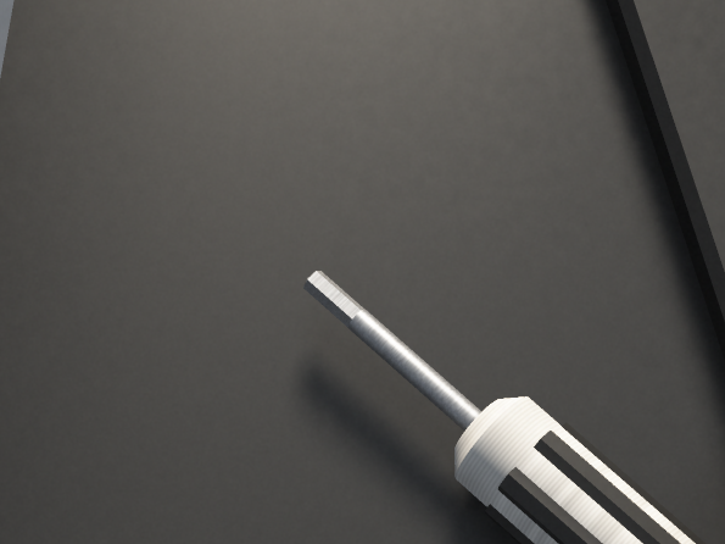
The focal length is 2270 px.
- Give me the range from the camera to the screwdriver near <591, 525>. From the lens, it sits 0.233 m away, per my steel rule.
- 0.233 m
